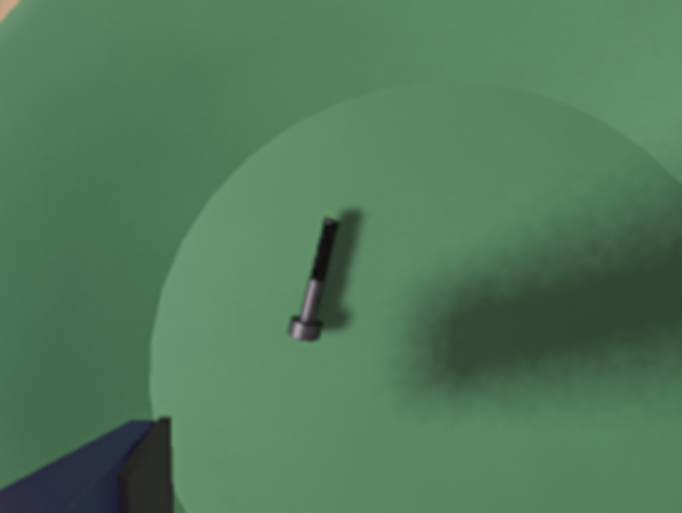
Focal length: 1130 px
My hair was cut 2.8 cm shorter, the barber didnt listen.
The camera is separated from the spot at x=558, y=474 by 20 cm.
